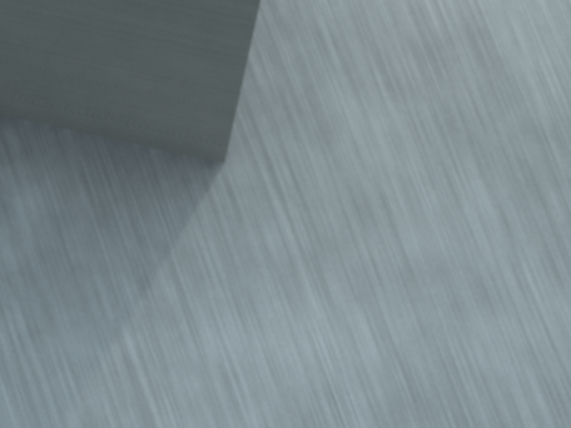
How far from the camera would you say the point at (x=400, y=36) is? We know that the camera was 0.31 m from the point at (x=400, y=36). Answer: You said it's 0.31 m.
